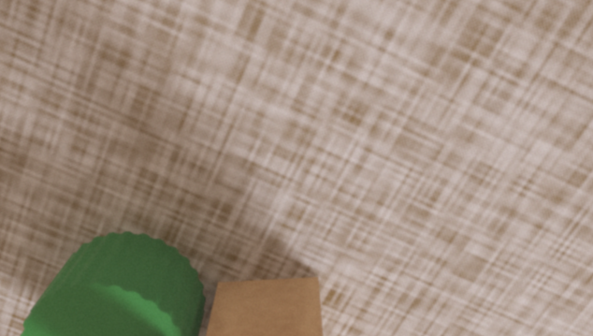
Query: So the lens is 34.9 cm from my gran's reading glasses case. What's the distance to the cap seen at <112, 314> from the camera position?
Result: Around 11.8 cm.
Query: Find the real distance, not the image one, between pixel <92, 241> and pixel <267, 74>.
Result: Roughly 6.2 cm in a straight line.
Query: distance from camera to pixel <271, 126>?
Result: It's roughly 12.8 cm from the lens.
